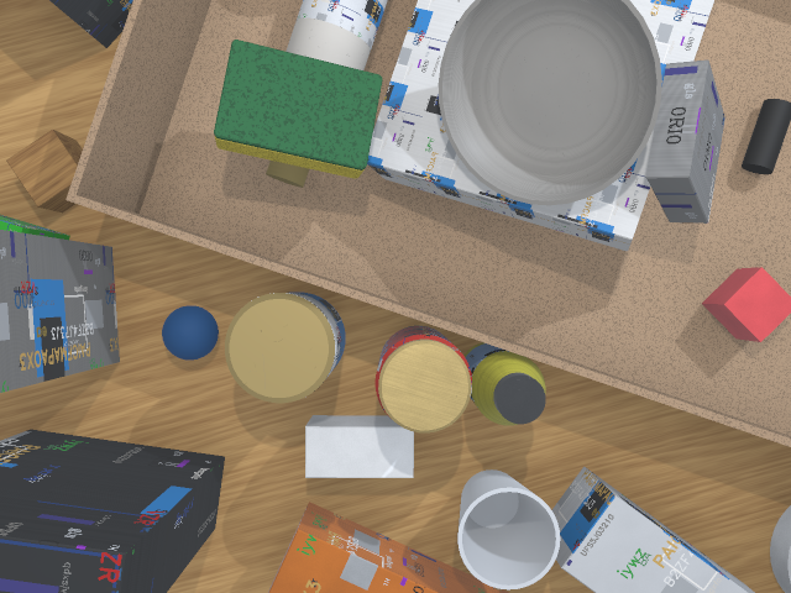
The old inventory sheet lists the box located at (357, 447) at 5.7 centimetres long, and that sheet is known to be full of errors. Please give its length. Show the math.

Depth ≈ 54.6 cm
Endpoints: (305, 446), (413, 446)
Apparent size = 413 − 305 = 108 px
Focal length ≈ 730 px
True size = depth × apparent size ÷ focal length = 54.6 × 108 ÷ 730 = 8.1 cm
